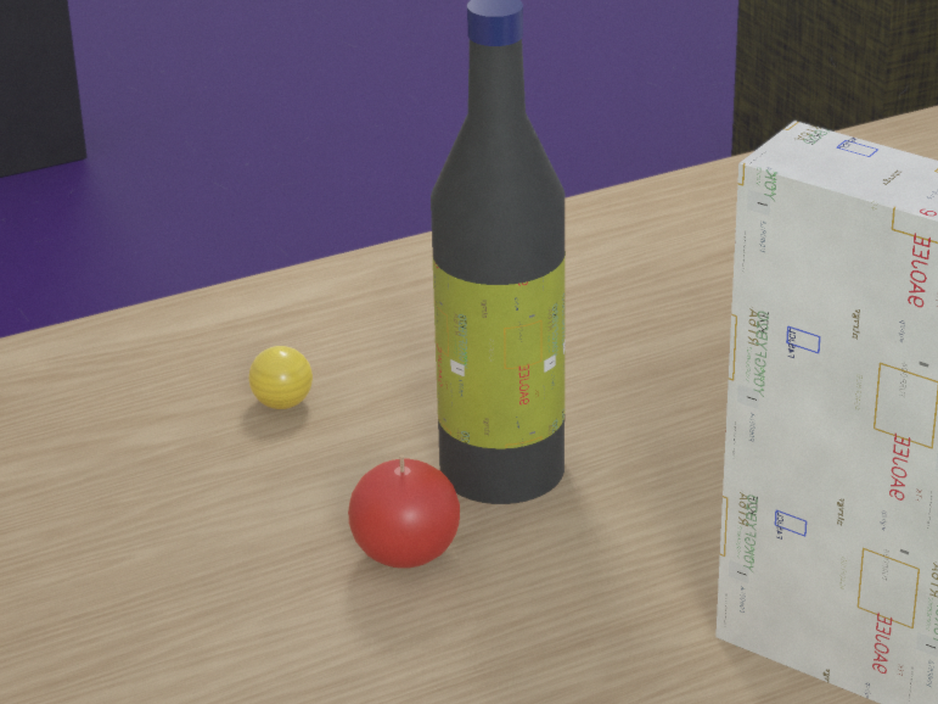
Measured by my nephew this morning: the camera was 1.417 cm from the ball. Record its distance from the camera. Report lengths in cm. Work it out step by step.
1.417 cm can't be right, so I'll go by the picture.
True size: about 3.9 cm
Edges: (248, 377), (312, 377)
Size in pixels = 312 - 248 = 64 px
Focal length: about 2270 px
Depth = focal length * true size / size in pixels = 2270 * 3.9 / 64 = 138.3 cm
